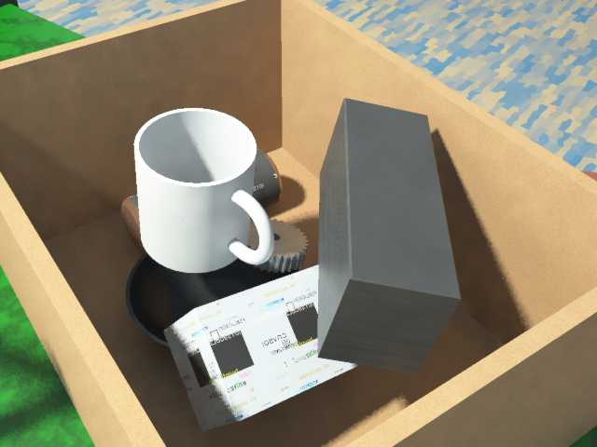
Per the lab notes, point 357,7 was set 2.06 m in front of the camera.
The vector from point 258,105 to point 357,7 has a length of 1.58 m.
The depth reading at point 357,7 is 2.06 m.
